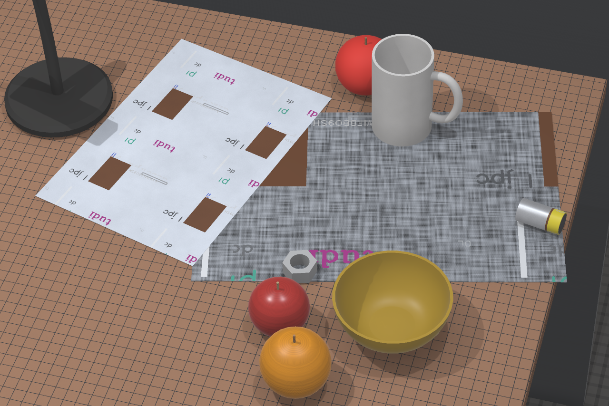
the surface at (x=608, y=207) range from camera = 8.7 ft
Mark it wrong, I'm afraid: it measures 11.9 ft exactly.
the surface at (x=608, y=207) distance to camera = 11.9 ft
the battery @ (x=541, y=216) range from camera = 9 ft
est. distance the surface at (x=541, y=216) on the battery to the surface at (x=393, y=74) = 1 ft
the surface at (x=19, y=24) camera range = 10.2 ft
